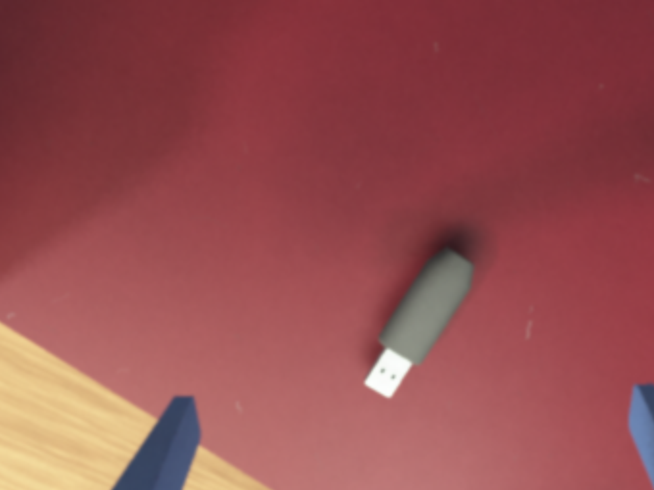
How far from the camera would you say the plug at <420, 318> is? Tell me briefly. The depth is 19.2 cm.
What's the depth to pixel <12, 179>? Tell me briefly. Roughly 20 cm.
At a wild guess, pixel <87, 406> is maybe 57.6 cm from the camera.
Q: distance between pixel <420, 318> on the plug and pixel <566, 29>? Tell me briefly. That's roughly 9 cm.
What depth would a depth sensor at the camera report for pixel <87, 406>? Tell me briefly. Roughly 21.1 cm from the viewpoint.
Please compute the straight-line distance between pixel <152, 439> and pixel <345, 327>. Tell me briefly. Looks like 7.3 cm.
